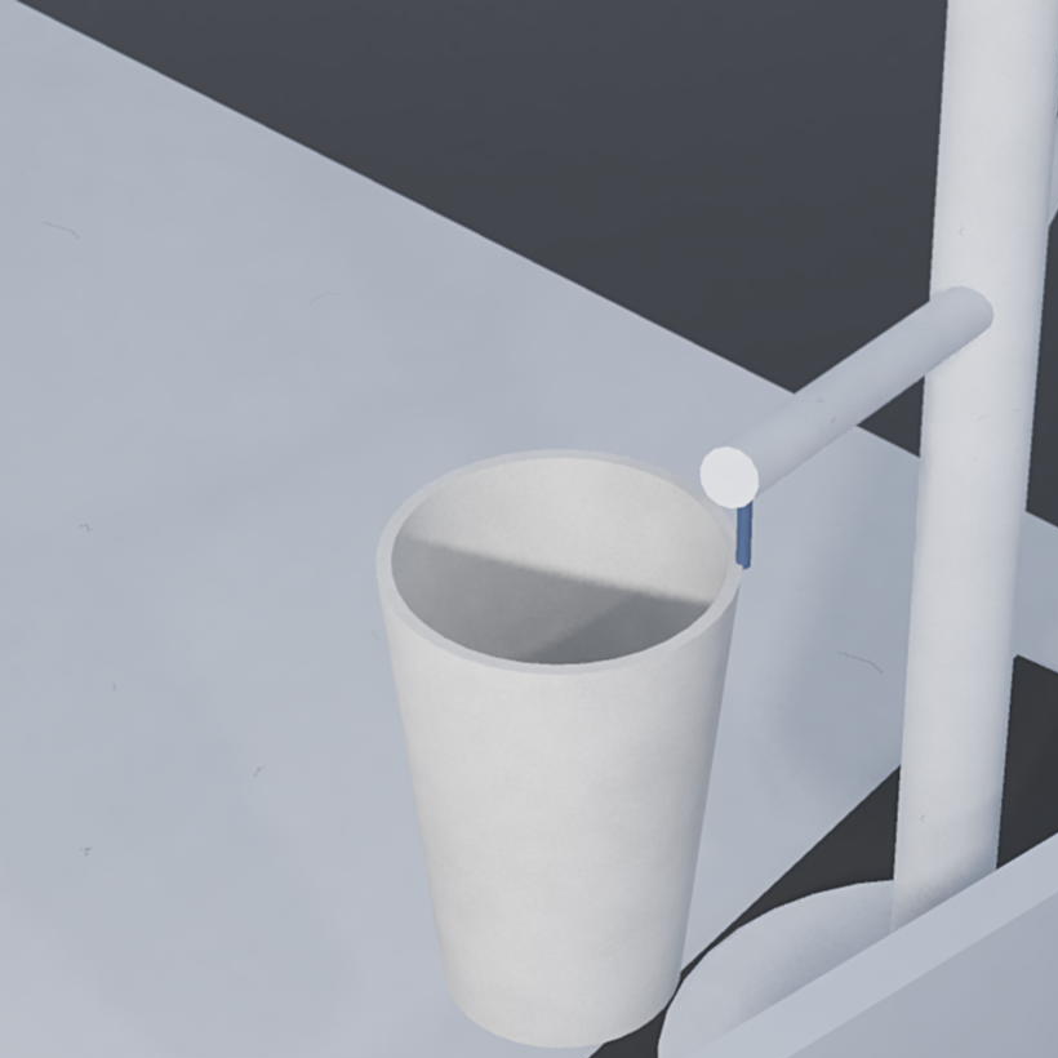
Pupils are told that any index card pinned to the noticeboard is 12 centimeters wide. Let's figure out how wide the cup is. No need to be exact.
roughly 6 centimeters
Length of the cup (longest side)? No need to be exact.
Looks like 13 centimeters.
